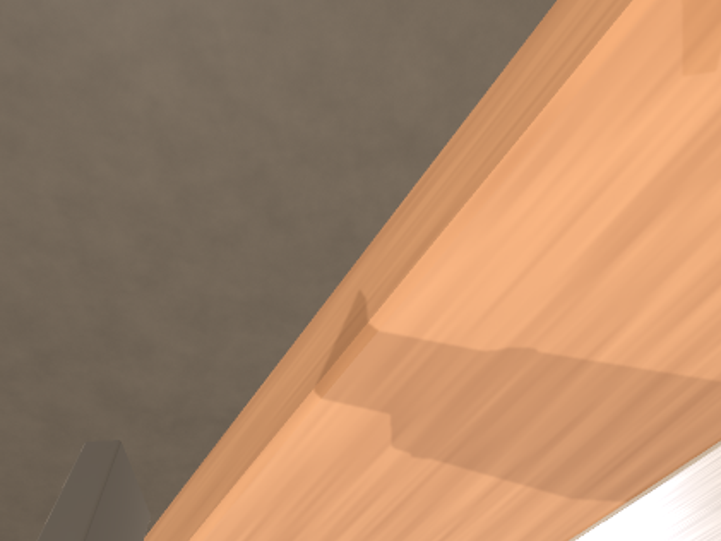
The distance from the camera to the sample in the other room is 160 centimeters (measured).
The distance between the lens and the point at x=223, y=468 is 17.4 centimeters.
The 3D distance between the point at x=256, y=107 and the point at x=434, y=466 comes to 66 centimeters.
